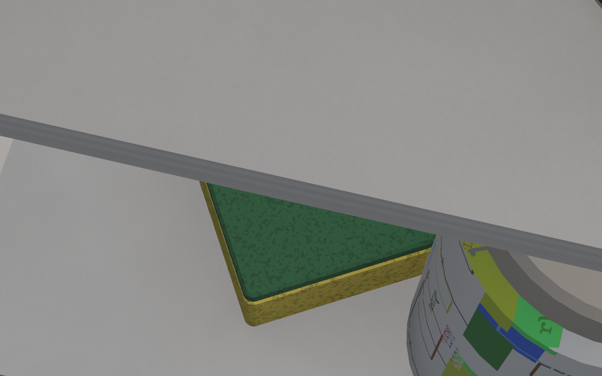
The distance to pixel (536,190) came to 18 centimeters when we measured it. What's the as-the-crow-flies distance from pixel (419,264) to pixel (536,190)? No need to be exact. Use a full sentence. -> The vector from pixel (419,264) to pixel (536,190) has a length of 19 centimeters.
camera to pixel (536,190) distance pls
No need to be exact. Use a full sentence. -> Pixel (536,190) has a depth from the camera of 18 centimeters.
